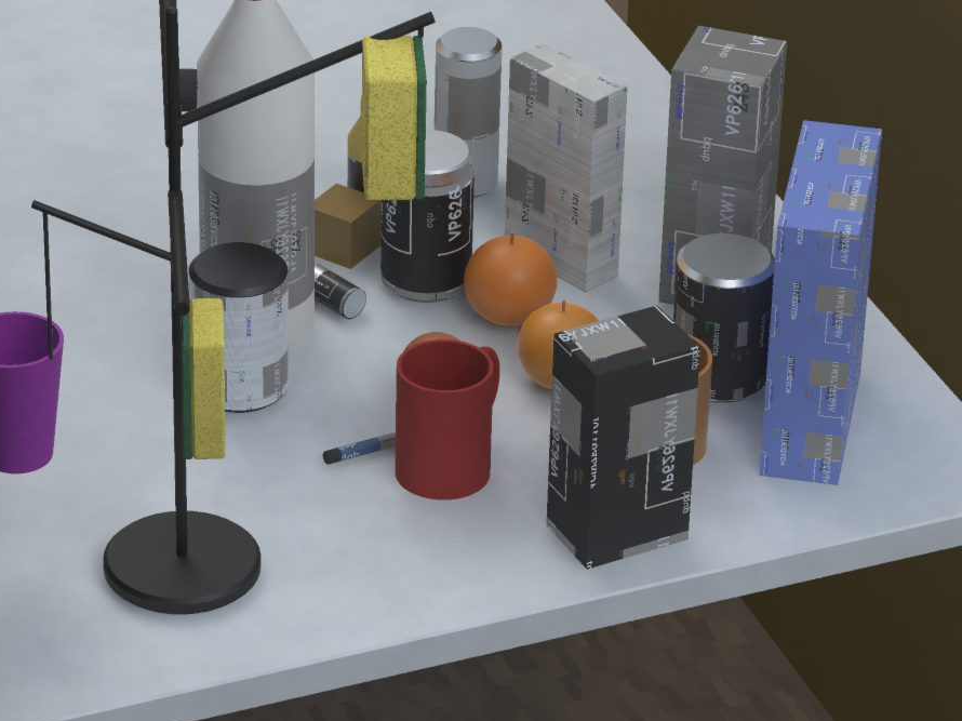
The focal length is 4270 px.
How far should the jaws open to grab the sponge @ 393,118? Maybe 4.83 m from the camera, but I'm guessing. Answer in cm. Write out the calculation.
Distance ≈ 278.7 cm
Edges: (362, 117), (425, 118)
Span in pixels = √((425 − 362)² + (118 − 117)²) = 63 px
Physical span = distance × span in pixels / focal length = 278.7 × 63 / 4270 = 4.1 cm
